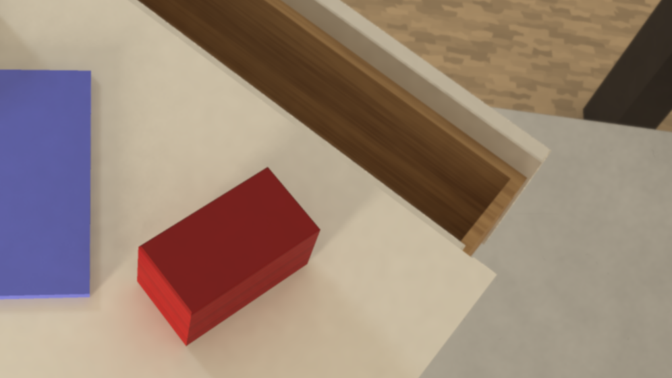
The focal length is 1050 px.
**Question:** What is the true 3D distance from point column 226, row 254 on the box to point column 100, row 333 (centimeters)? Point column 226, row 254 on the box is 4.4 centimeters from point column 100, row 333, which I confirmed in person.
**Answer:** 4.4 cm

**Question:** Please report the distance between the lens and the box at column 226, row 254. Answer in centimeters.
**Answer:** 28.4 cm

